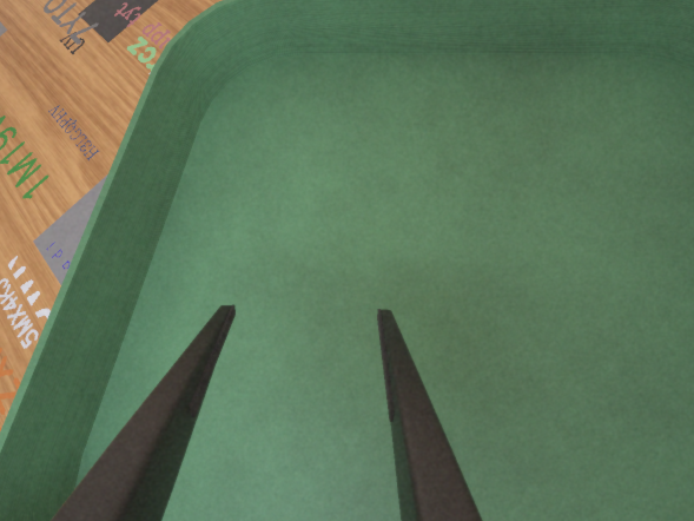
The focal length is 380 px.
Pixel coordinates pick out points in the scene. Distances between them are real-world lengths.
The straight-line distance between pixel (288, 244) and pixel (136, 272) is 3.3 inches.
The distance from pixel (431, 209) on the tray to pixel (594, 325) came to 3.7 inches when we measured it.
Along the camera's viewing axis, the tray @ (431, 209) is 8.1 inches out.
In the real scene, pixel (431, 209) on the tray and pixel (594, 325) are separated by 3.7 inches, point to point.
